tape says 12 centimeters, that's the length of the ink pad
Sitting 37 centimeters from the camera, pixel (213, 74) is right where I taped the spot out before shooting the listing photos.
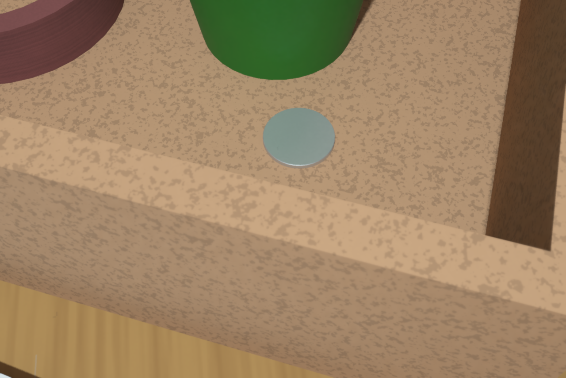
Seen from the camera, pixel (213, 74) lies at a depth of 37 centimeters.
